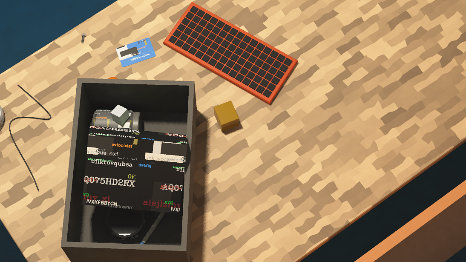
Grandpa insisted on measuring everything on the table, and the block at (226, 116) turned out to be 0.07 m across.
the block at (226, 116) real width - 0.07 m.
